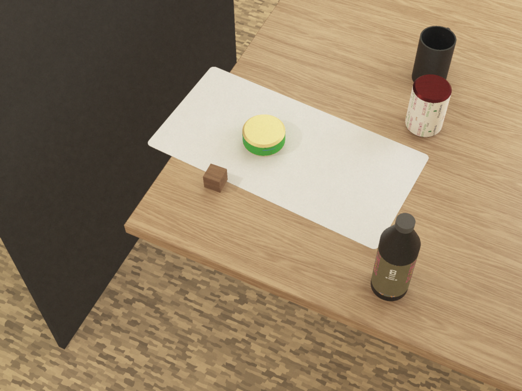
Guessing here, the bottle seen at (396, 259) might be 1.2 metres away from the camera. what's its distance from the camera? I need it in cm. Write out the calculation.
True size ≈ 6.3 cm
Edge pixels: (377, 252), (415, 261)
Apparent size = √((415 − 377)² + (261 − 252)²) = 39 px
Focal length ≈ 770 px
Depth = focal length × true size / apparent size = 770 × 6.3 / 39 = 124.4 cm
